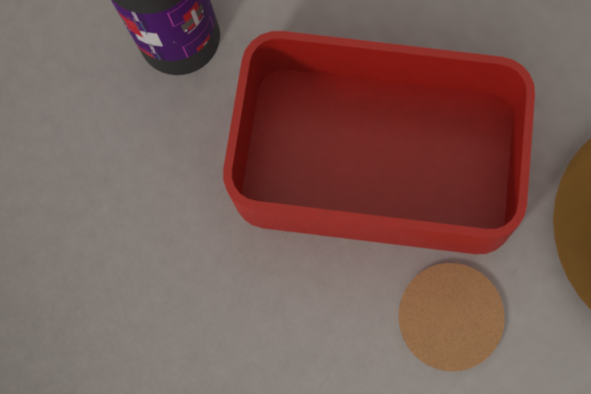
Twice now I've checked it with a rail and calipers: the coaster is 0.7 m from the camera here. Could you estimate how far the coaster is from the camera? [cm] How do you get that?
Depth ≈ 70.0 cm (from the question)
There's nothing to calculate: the depth is 70.0 cm.
